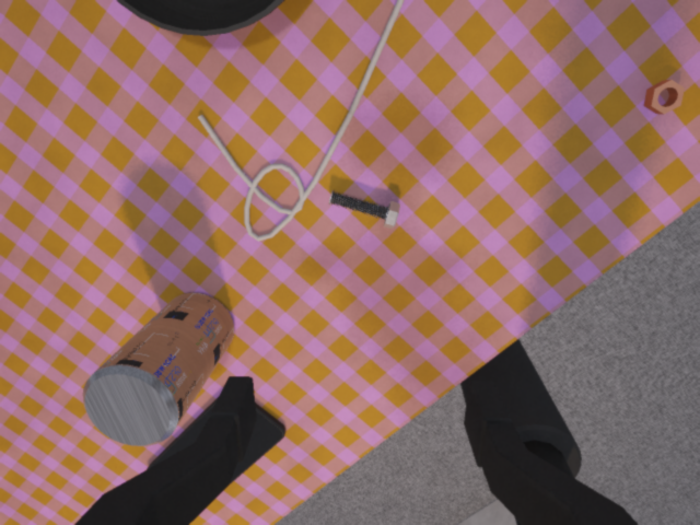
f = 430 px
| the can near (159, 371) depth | 287 millimetres |
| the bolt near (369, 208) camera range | 338 millimetres |
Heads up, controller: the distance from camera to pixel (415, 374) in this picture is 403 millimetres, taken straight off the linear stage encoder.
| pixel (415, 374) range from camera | 403 millimetres |
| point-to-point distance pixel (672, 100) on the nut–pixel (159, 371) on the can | 396 millimetres |
